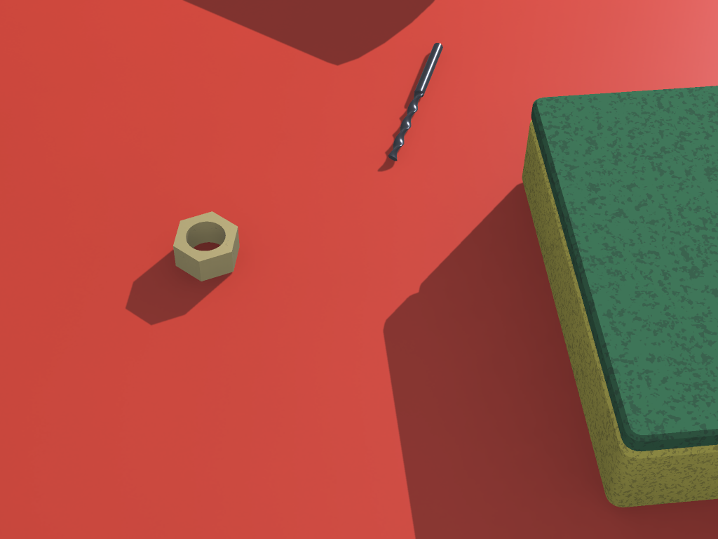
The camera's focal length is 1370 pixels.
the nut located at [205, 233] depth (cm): 38
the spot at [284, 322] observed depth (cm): 36
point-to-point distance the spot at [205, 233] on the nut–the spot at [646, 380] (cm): 13
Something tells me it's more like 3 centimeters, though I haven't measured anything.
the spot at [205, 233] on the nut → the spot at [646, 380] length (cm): 13
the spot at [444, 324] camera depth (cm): 36
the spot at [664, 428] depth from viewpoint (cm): 30
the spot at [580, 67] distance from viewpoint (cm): 43
